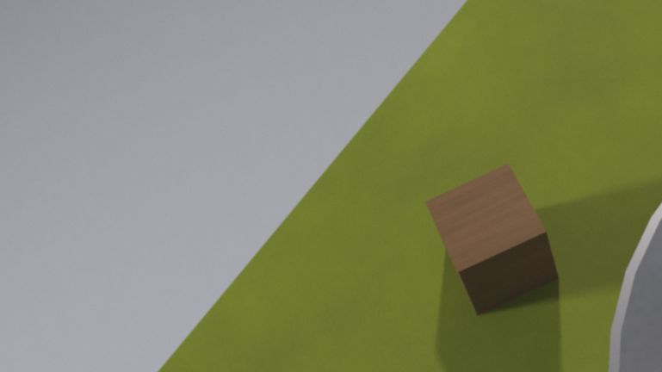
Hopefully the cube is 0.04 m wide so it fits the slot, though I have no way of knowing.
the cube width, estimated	0.033 m
